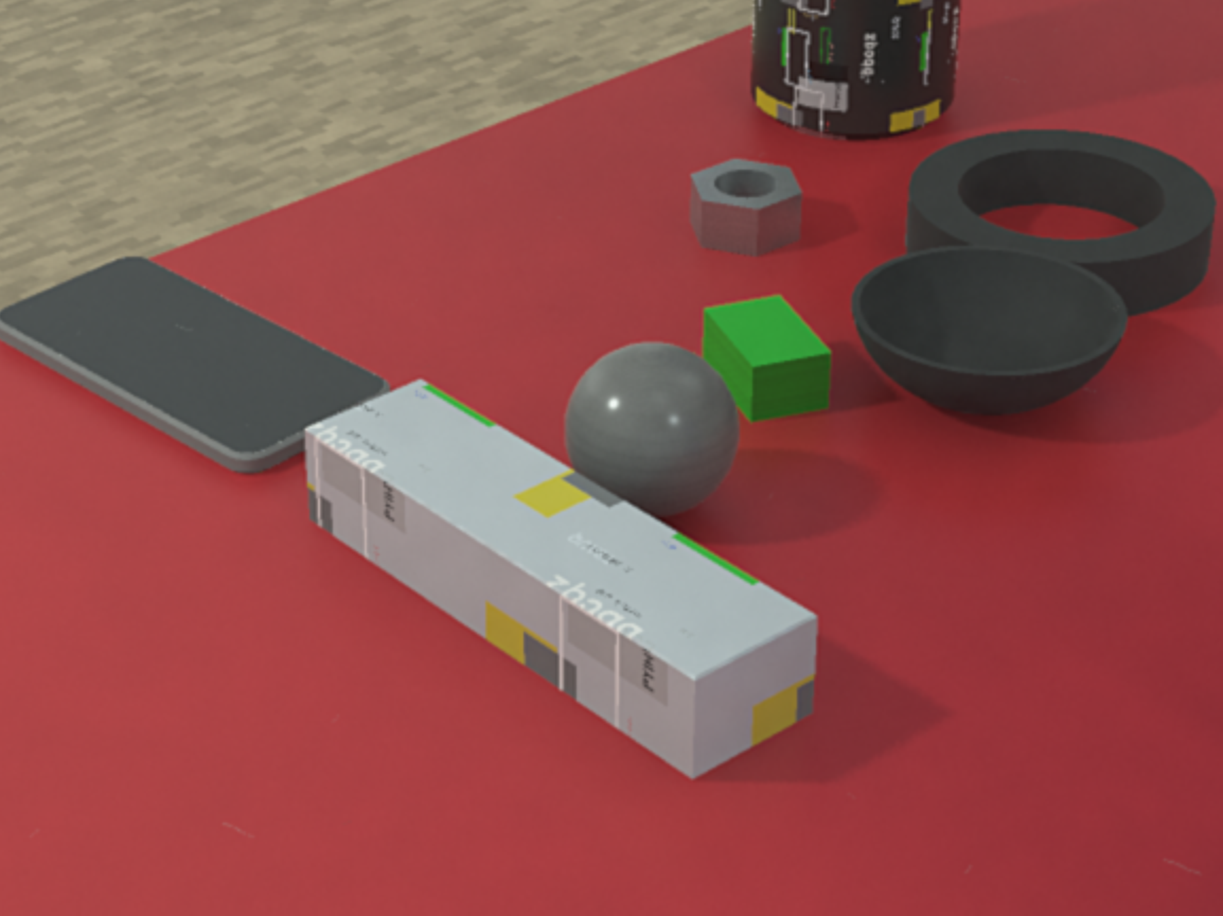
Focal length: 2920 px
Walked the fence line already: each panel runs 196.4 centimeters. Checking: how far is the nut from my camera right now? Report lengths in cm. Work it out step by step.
True span ≈ 4.1 cm
Edge pixels: (692, 207), (800, 207)
Apparent span = 800 − 692 = 108 px
Distance = focal length × true span ÷ apparent span = 2920 × 4.1 ÷ 108 = 110.9 cm
